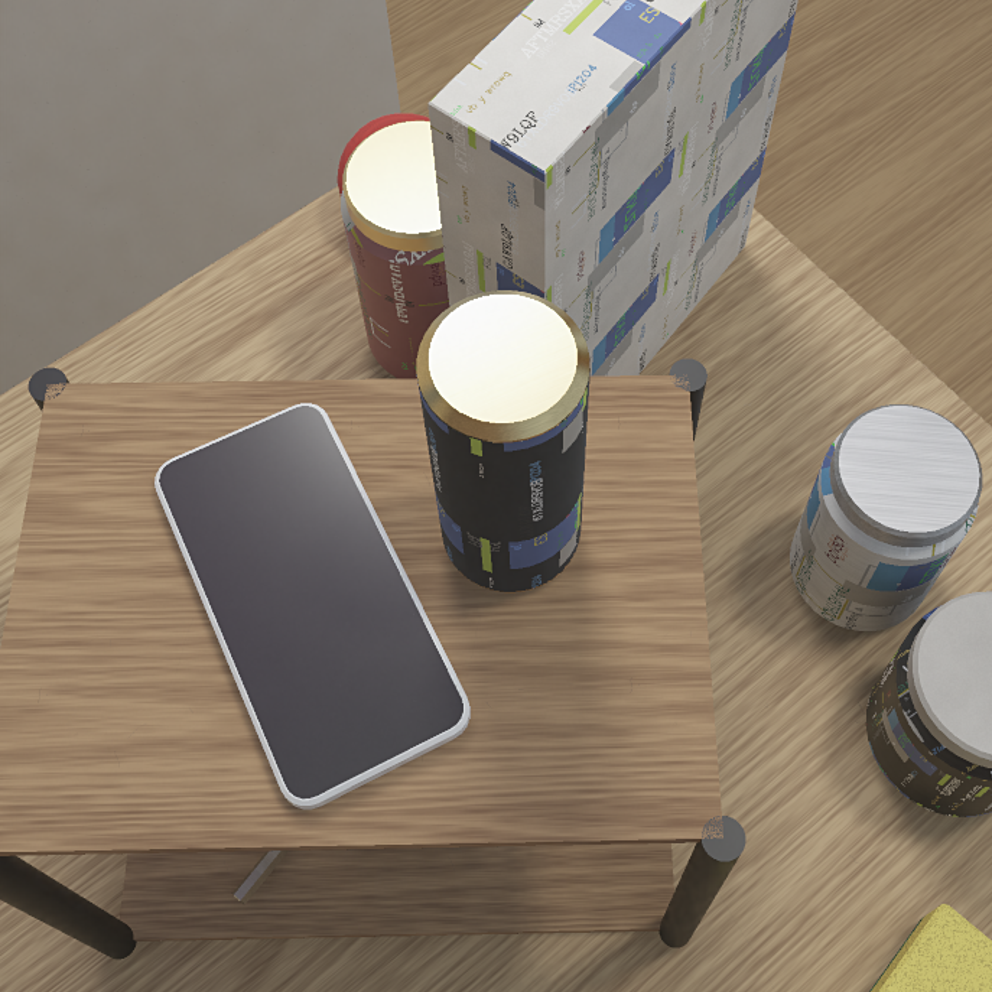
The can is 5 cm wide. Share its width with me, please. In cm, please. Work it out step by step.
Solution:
Real size ≈ 5.0 cm (given)
No estimate is needed, so the answer is 5.0 cm.
